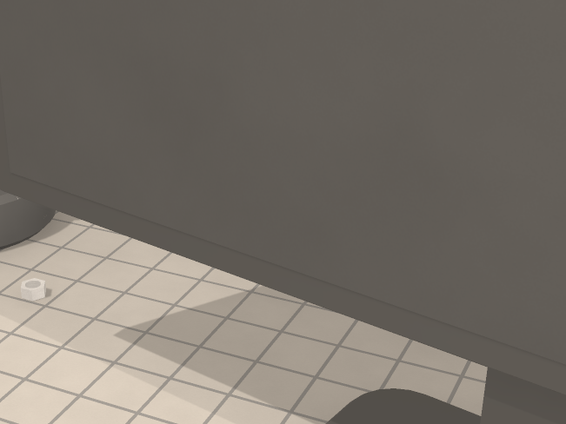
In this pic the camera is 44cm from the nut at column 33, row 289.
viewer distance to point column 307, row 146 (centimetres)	28
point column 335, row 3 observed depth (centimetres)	26
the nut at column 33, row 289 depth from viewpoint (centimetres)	44
